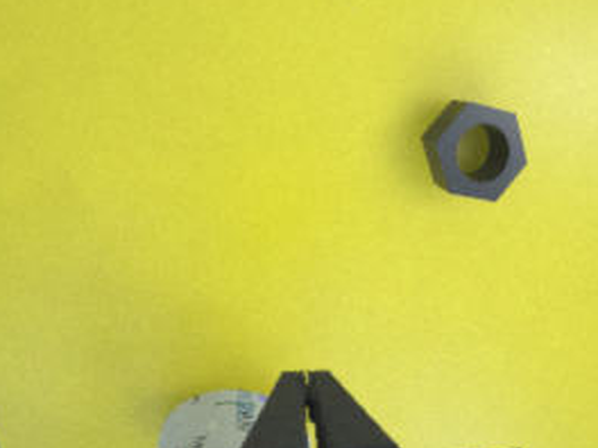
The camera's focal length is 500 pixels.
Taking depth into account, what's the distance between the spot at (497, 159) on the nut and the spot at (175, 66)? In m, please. 0.12 m
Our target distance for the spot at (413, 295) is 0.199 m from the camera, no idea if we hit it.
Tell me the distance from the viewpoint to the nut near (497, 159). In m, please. 0.172 m
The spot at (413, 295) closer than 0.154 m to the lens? Nope
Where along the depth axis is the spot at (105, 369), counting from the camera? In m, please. 0.195 m
